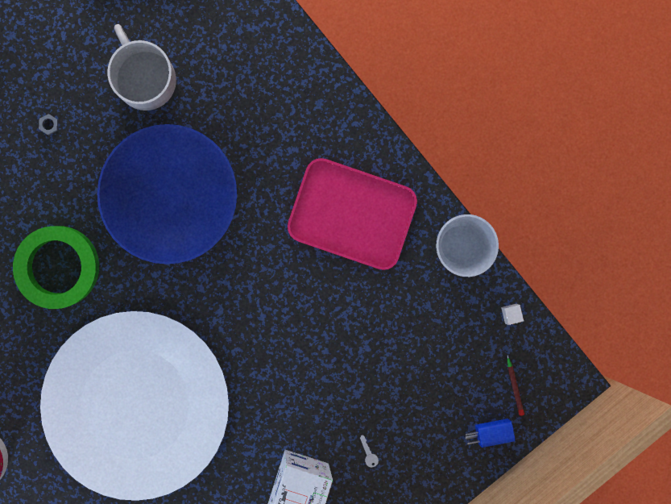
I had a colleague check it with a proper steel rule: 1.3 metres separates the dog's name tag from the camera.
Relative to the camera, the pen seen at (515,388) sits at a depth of 2.16 metres.
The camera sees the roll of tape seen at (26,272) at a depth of 2.12 metres.
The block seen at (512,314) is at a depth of 2.14 metres.
